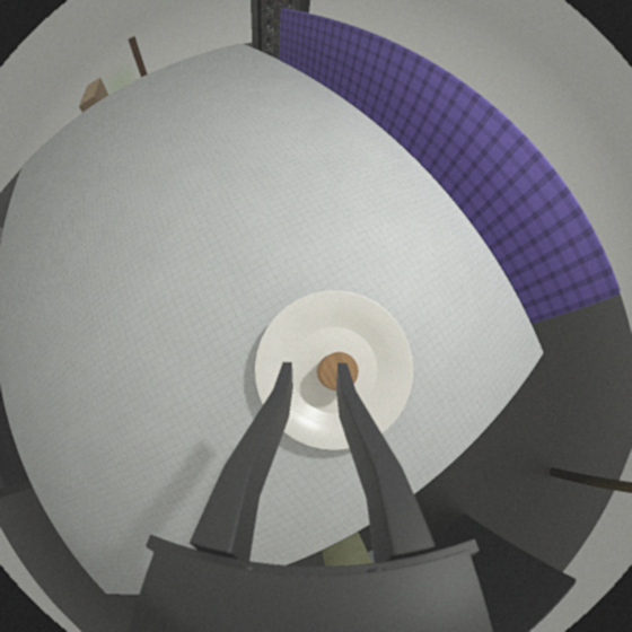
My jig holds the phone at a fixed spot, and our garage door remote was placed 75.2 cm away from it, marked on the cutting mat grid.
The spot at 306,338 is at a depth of 28.3 cm.
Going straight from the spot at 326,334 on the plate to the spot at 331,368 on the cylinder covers 5.1 cm.
